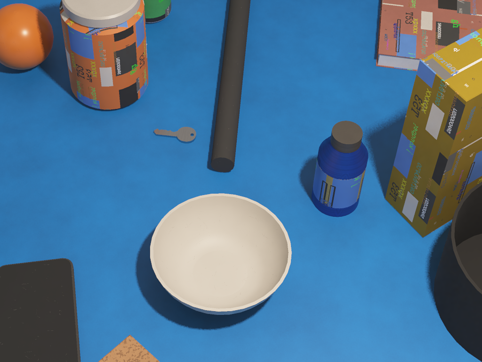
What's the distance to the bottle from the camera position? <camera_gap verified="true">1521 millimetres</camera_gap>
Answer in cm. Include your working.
Distance ≈ 152.1 cm (your figure)
So the depth is 152.1 cm.
